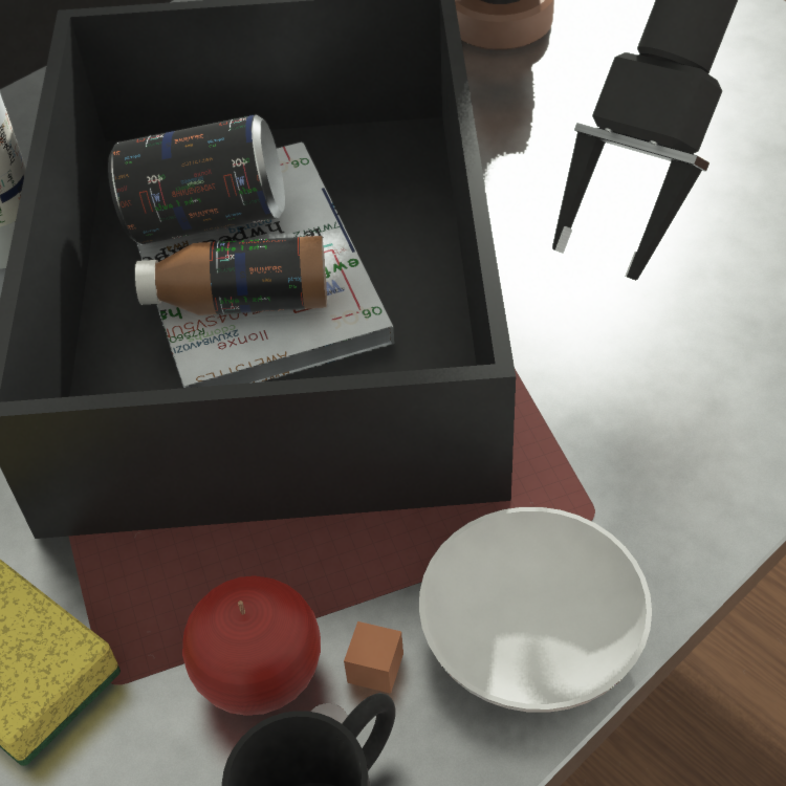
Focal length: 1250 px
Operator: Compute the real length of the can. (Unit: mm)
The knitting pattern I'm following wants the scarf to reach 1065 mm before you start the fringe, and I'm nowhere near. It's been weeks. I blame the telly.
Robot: about 119 mm
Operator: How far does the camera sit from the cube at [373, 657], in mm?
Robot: about 693 mm
